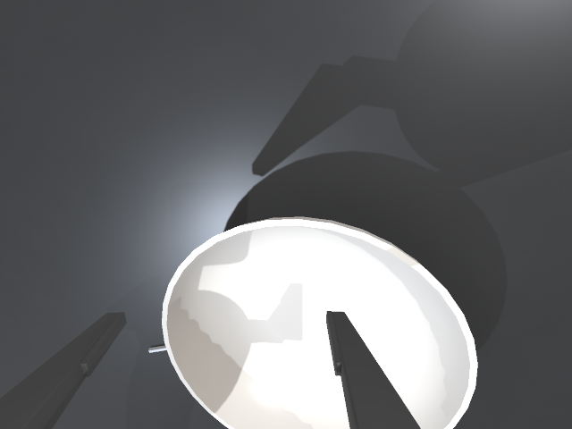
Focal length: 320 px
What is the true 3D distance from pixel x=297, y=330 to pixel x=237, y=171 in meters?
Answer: Roughly 0.107 m
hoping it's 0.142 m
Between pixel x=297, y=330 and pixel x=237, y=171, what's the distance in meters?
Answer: Roughly 0.107 m
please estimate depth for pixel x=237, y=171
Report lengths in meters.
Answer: Roughly 0.179 m
